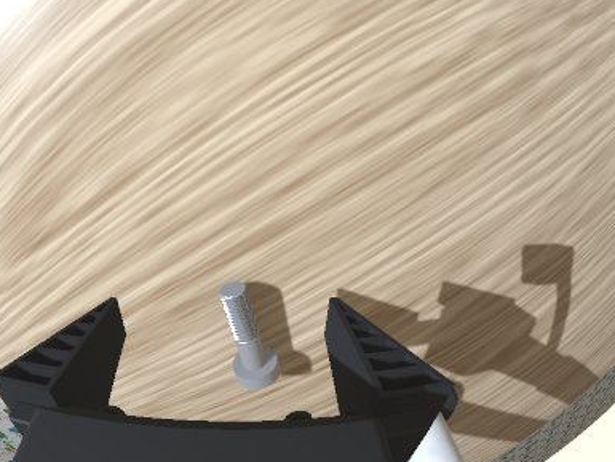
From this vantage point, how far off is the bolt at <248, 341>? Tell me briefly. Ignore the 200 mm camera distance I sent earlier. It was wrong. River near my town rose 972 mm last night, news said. 198 mm.
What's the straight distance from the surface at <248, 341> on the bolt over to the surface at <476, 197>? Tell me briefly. Around 172 mm.
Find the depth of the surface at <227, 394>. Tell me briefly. 248 mm.
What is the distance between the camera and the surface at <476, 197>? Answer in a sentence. The camera is 212 mm from the surface at <476, 197>.
